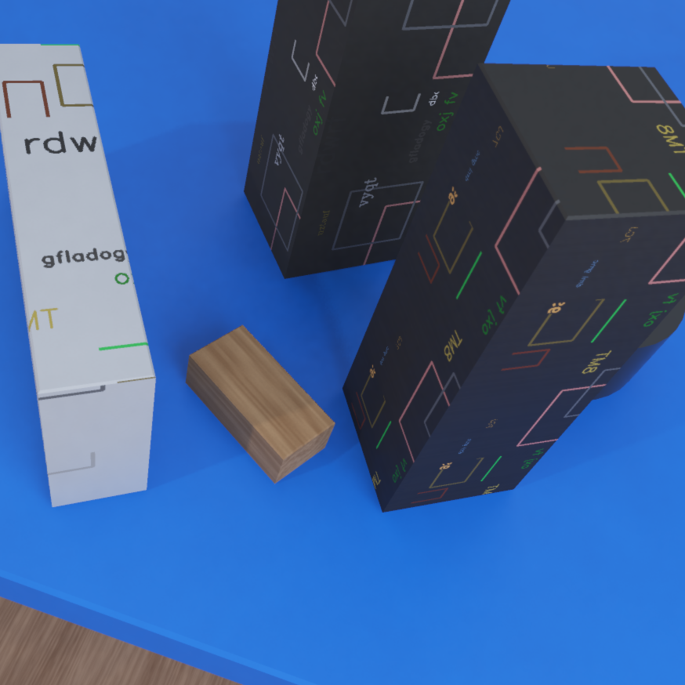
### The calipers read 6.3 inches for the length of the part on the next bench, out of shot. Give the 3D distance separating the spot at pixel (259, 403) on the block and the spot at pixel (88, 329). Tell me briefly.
3.8 inches or so.

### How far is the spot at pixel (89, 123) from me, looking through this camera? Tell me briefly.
13.6 inches.

